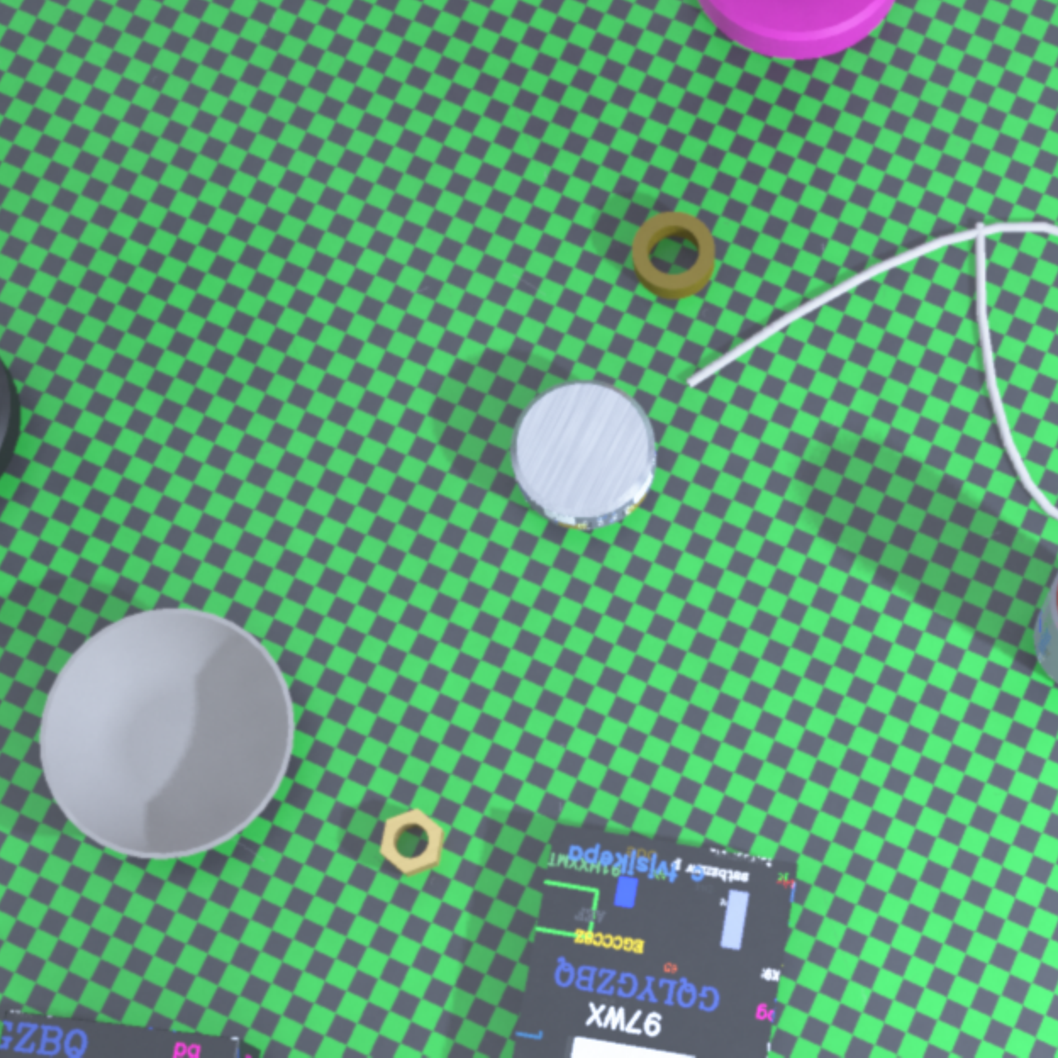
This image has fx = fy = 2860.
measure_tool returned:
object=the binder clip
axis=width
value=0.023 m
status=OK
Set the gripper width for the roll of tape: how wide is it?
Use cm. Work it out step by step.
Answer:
Depth ≈ 172.9 cm
Edge pixels: (633, 256), (714, 256)
Apparent size = 714 - 633 = 81 px
True size = depth * apparent size / focal length = 172.9 * 81 / 2860 = 4.9 cm
